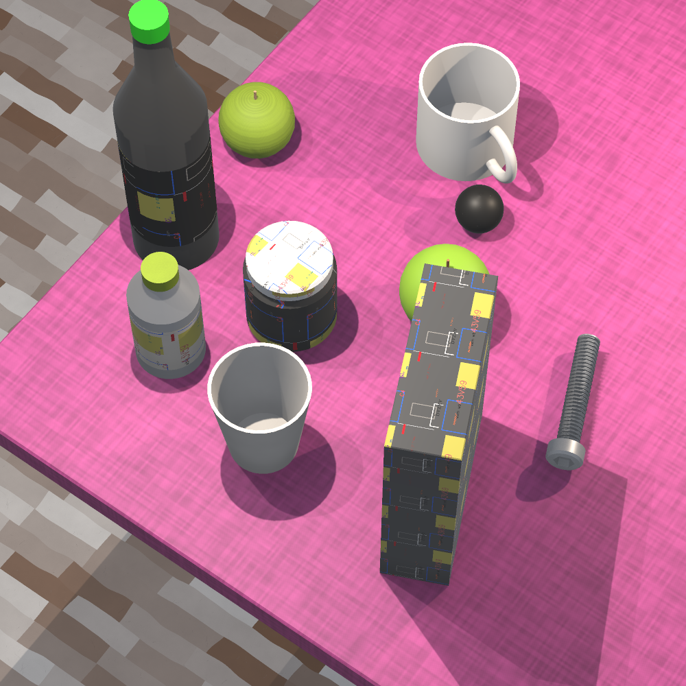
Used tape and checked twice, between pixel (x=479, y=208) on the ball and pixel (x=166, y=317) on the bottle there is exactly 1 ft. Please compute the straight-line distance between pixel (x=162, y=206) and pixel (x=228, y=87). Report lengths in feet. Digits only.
4

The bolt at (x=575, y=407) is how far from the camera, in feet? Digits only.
6

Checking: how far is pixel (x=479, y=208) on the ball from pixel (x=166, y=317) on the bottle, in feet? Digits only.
1

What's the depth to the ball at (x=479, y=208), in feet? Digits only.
6

